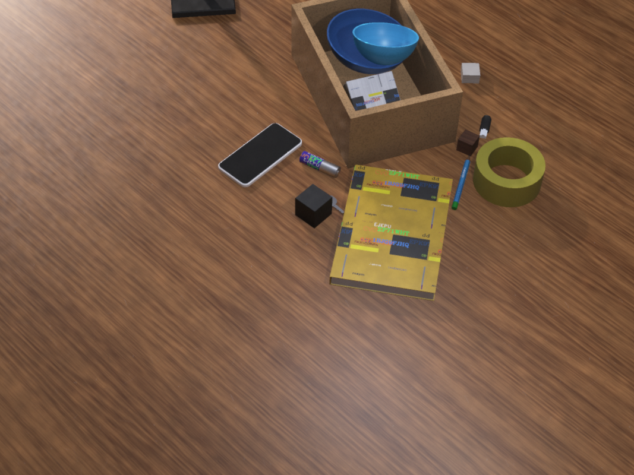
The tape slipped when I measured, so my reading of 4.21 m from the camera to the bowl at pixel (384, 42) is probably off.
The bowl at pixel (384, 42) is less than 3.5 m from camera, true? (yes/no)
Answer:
yes
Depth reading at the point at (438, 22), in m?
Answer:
2.3 m
